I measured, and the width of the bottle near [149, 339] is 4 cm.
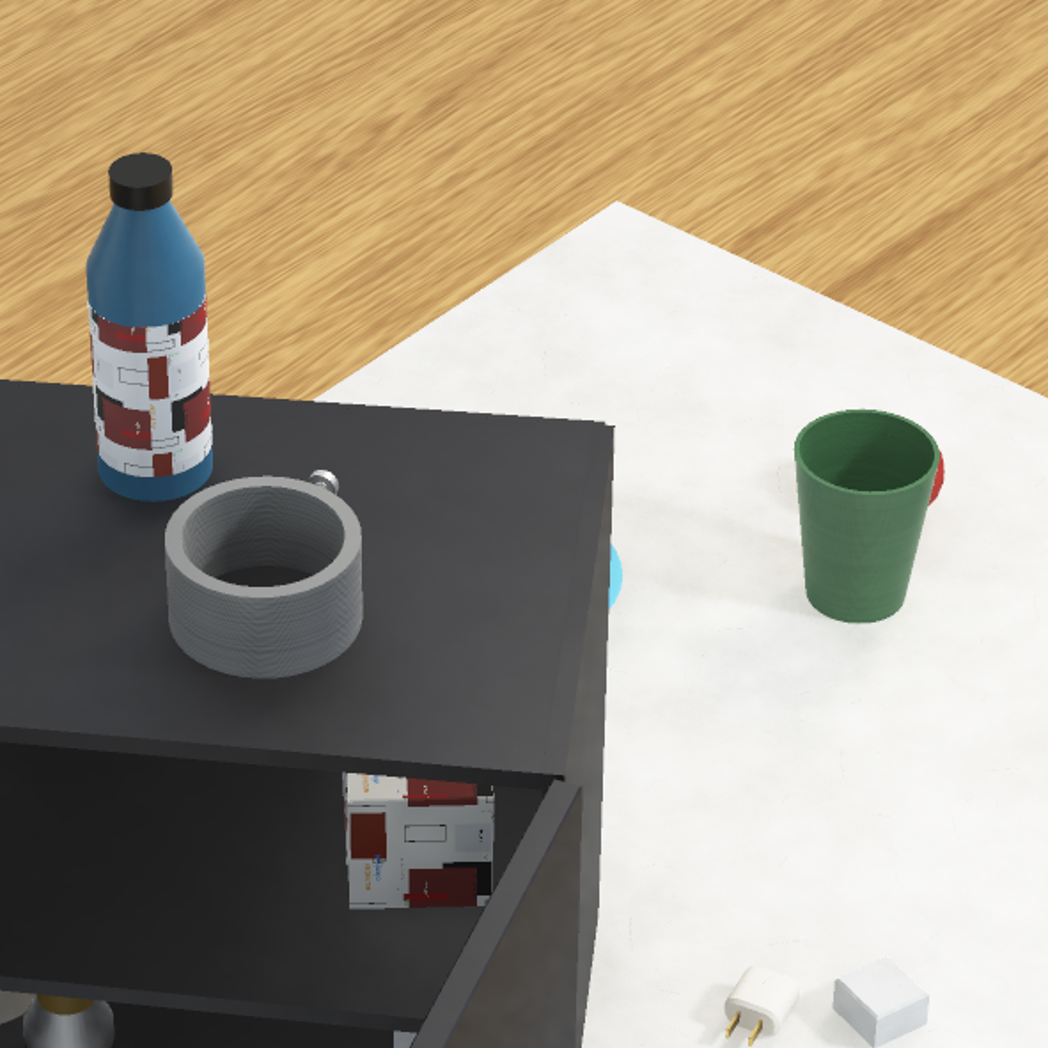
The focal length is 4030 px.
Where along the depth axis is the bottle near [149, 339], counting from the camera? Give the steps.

Real span ~ 4.0 cm (given)
Opposite edges: (91, 330), (206, 323)
Span in pixels = sqrt((206 - 91)**2 + (330 - 323)**2) = 115 px
Distance from the camera = focal length * real span / span in pixels = 4030 * 4.0 / 115 = 140.2 cm
